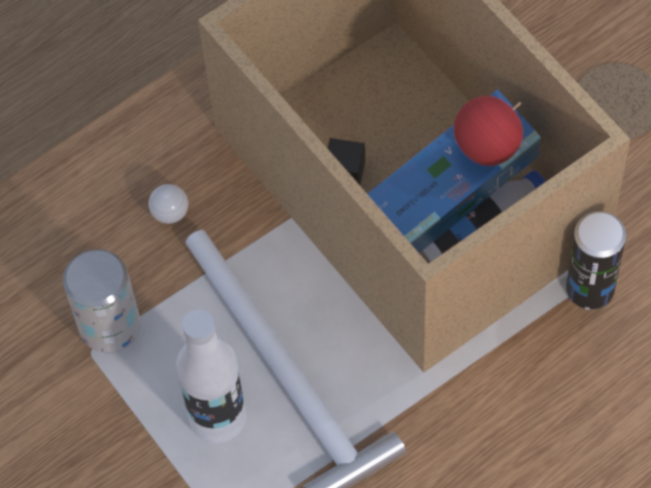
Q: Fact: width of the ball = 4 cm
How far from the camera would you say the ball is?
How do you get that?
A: True size ≈ 4.0 cm, as given
Endpoints: (149, 204), (187, 204)
Size in the image = 187 − 149 = 38 px
Focal length ≈ 2080 px
Depth = focal length × true size / size in the image = 2080 × 4.0 / 38 = 218.9 cm
